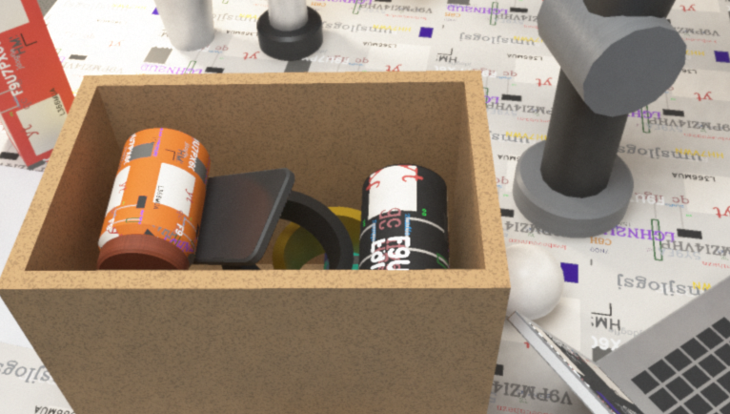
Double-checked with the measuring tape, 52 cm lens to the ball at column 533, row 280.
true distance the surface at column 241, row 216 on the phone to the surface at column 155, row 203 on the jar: 5 cm
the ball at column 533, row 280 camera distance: 52 cm
